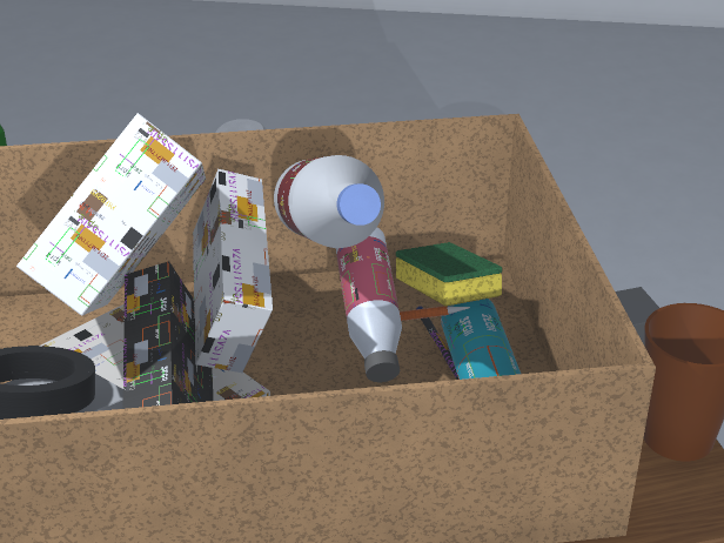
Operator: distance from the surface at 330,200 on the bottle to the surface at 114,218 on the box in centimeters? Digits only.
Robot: 16.5
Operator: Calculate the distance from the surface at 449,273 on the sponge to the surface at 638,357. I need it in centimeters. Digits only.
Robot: 25.4
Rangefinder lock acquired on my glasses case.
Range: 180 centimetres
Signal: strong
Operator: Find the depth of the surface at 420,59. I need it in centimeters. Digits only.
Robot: 364.6
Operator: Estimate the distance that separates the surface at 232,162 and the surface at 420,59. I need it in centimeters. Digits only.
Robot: 256.2
